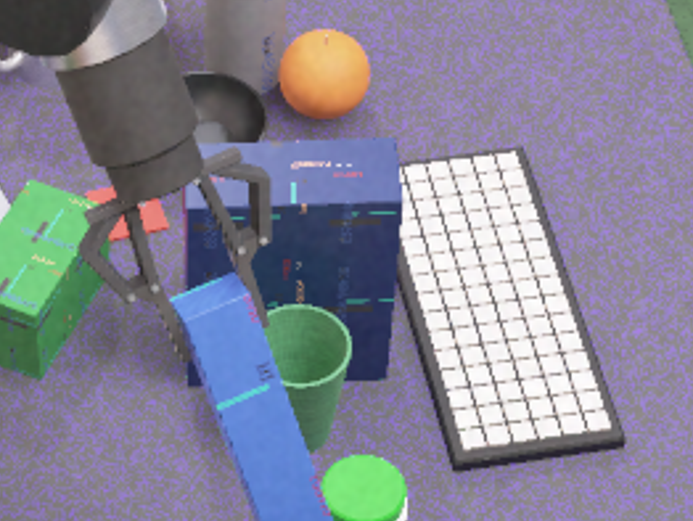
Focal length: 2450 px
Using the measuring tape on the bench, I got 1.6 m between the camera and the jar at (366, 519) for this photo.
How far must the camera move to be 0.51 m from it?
1.09 m

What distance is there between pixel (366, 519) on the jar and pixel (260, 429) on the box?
About 0.19 m

